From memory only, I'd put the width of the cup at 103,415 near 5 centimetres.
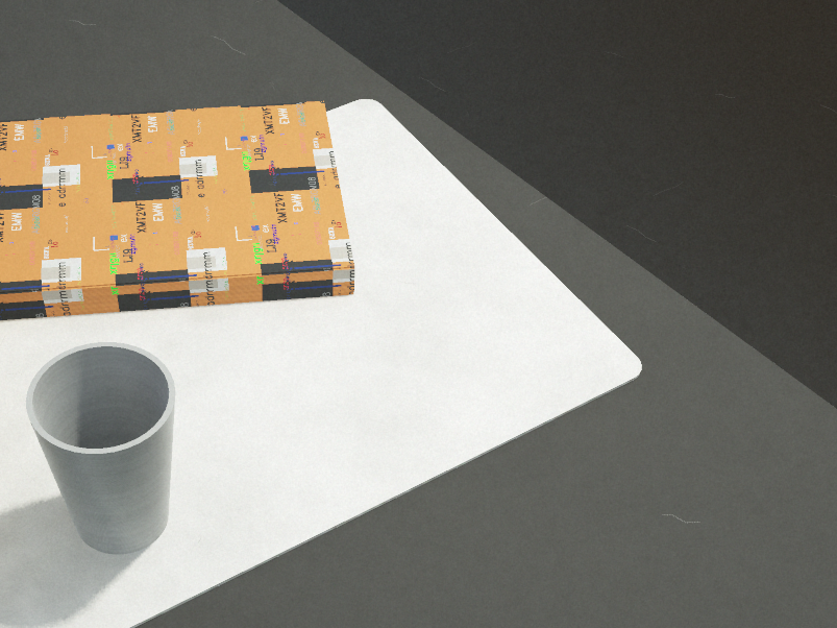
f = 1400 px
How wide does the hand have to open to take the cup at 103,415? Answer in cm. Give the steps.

Distance from the camera ≈ 64.9 cm
Endpoints: (42, 448), (171, 448)
Size in pixels = 171 − 42 = 129 px
Real size = distance from the camera × size in pixels ÷ focal length = 64.9 × 129 ÷ 1400 = 6.0 cm
